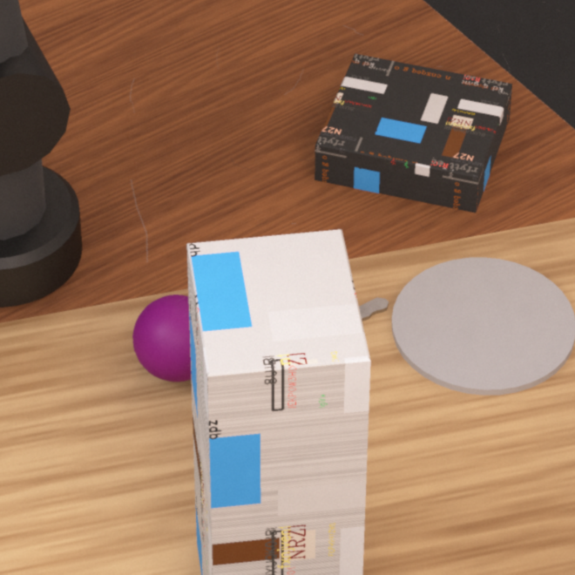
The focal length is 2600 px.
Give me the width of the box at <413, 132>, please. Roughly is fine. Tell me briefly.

About 0.1 meters across.

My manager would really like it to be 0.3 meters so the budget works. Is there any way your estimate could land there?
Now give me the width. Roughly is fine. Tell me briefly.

Around 0.1 meters across.

